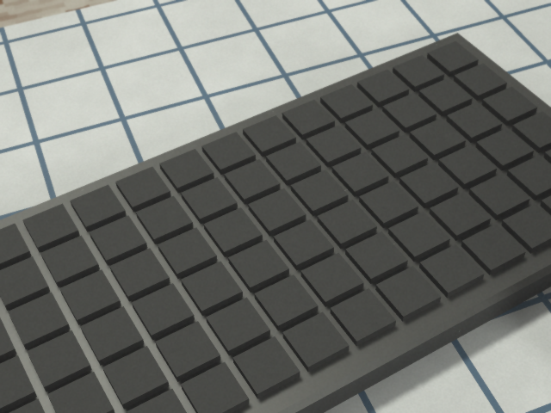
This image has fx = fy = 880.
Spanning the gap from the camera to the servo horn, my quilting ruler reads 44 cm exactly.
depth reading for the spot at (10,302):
31 cm
